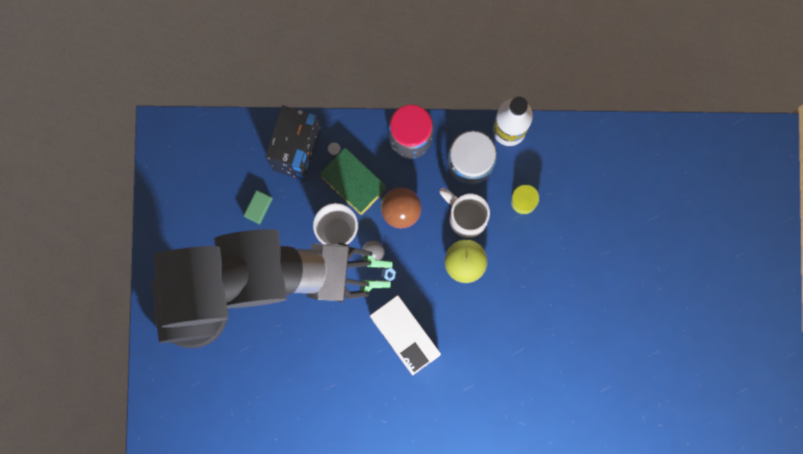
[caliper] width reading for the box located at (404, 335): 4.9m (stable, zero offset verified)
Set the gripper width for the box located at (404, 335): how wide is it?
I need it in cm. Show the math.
4.9m can't be right, so I'll go by the picture.
Depth ≈ 276.0 cm
Opposite edges: (391, 345), (419, 325)
Apparent span = sqrt((419 - 391)^2 + (345 - 325)^2) = 34 px
Focal length ≈ 1600 px
Real span = depth * apparent span / focal length = 276.0 * 34 / 1600 = 5.9 cm
